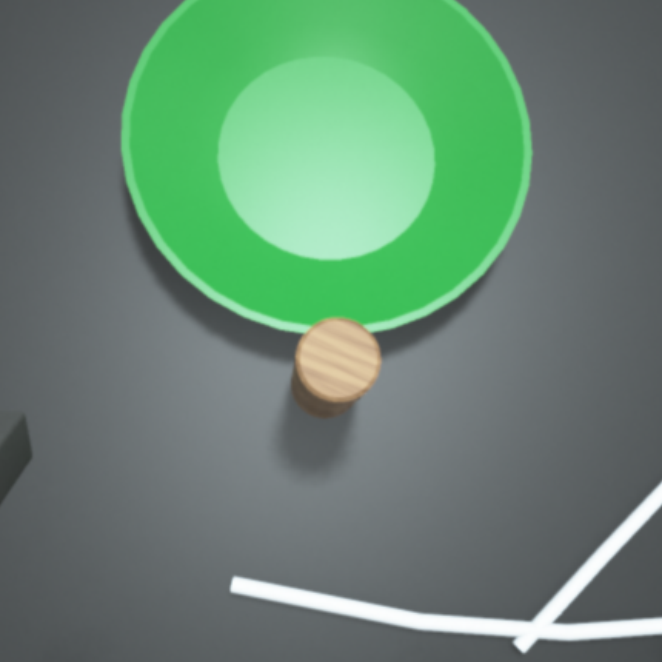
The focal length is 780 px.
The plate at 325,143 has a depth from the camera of 329 millimetres.
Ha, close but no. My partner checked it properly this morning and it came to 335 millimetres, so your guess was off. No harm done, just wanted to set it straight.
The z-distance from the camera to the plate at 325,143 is 335 millimetres.
